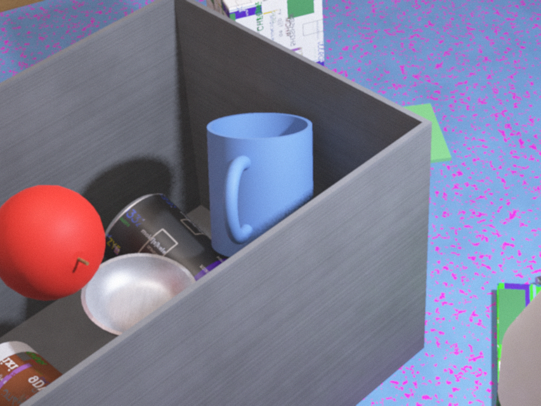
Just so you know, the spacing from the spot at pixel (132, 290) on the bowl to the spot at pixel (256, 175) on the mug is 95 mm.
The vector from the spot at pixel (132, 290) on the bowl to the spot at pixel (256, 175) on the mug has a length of 95 mm.
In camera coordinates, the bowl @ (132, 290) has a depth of 670 mm.
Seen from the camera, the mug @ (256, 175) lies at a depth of 649 mm.
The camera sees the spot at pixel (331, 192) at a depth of 584 mm.
